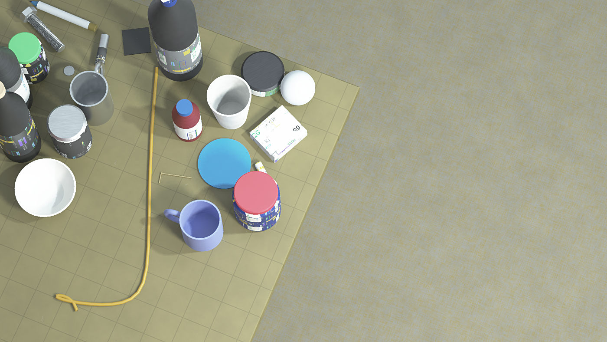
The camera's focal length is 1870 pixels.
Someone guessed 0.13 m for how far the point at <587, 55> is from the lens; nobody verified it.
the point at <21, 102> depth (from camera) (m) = 3.42
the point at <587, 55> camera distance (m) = 4.35
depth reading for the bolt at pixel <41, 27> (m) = 3.66
